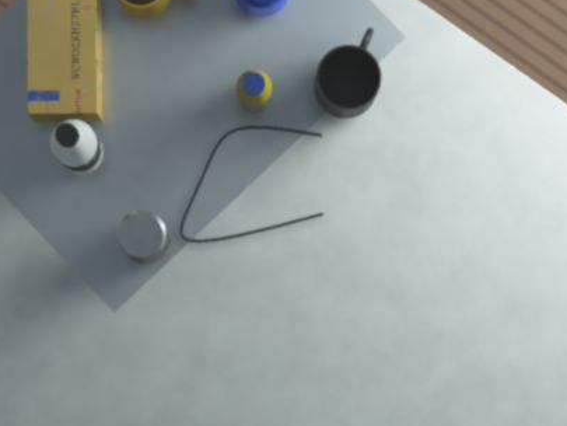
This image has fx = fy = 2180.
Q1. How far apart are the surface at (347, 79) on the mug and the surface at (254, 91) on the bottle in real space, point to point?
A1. 19 cm

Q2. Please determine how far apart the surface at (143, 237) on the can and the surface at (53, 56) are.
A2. 27 cm

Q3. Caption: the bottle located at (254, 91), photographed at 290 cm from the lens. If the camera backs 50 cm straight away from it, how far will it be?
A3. 340 cm

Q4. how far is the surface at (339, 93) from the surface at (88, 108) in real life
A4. 36 cm

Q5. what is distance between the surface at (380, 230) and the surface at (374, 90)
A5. 20 cm

